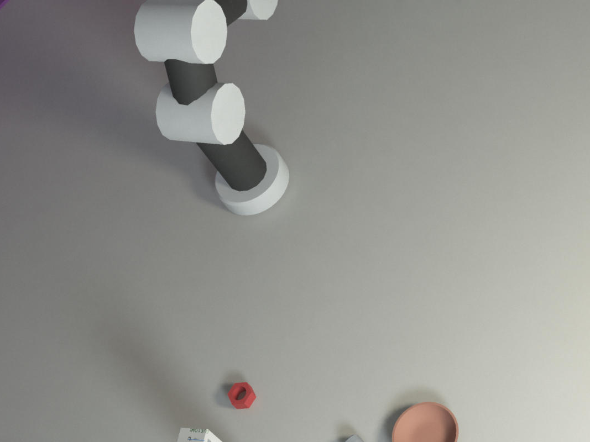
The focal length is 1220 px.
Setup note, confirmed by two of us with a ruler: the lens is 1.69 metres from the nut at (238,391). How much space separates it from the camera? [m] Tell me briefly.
According to the information above, 1.69 metres.
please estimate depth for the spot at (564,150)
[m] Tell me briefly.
That's 1.7 metres.
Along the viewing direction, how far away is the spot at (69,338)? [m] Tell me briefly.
That's 1.87 metres.
